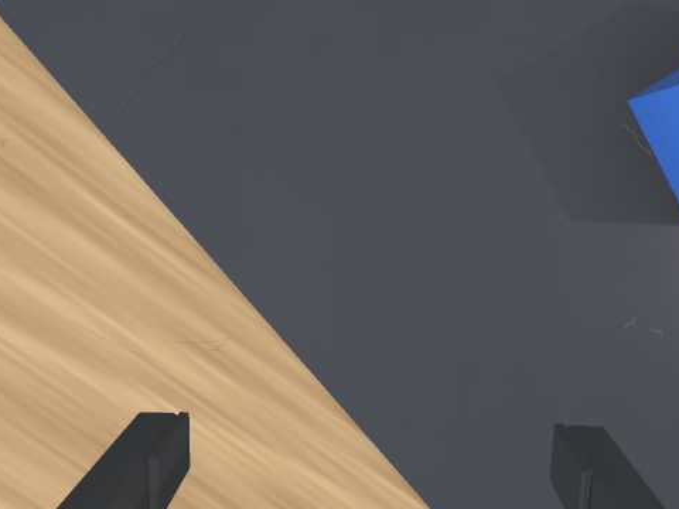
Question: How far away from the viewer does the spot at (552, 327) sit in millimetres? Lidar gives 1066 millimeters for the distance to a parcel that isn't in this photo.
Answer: 241

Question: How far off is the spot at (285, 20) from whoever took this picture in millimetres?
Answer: 224

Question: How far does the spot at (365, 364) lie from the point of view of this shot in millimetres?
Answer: 235

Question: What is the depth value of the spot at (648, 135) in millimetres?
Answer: 238

